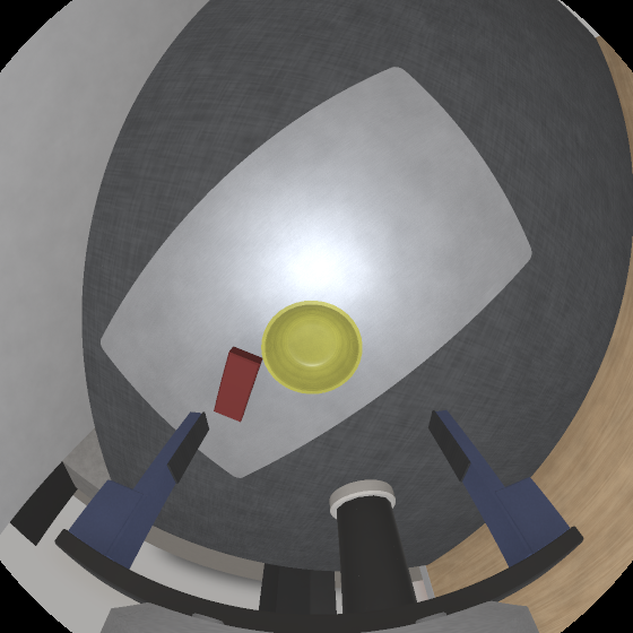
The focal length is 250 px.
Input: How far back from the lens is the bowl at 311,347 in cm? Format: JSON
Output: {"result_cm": 21}
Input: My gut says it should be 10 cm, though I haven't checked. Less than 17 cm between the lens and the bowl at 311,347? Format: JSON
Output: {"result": false}
